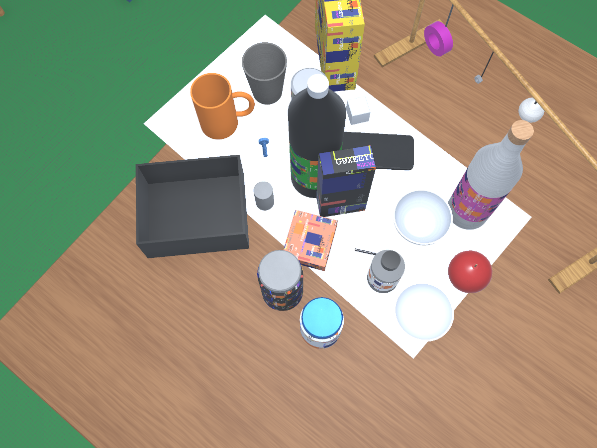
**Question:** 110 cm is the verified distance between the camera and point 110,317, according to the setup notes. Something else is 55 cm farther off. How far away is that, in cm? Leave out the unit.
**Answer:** 165

